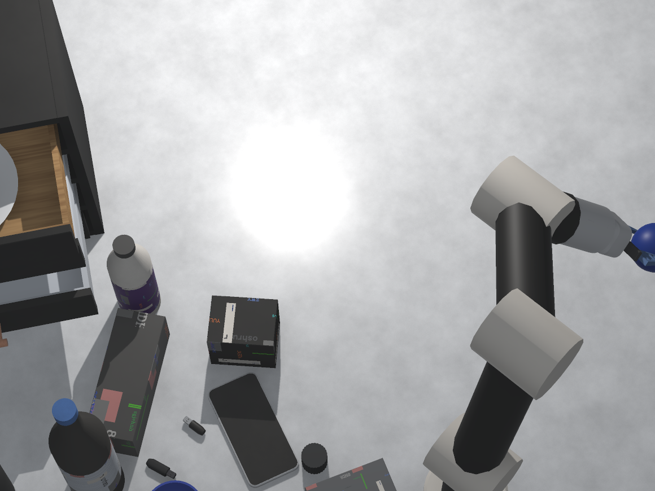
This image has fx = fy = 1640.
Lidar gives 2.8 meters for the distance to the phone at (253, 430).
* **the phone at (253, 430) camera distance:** 2.8 meters
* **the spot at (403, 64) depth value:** 3.12 meters
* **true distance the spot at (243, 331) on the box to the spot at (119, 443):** 0.28 meters
